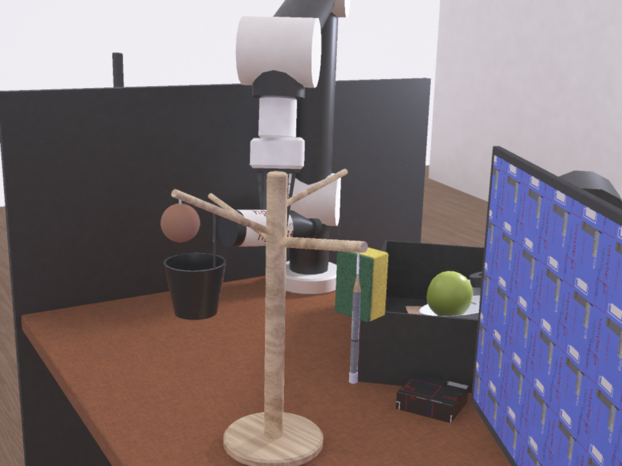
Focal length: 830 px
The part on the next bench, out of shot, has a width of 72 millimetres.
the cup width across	73 millimetres
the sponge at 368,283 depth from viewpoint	1116 millimetres
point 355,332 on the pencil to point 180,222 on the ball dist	245 millimetres
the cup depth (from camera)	1132 millimetres
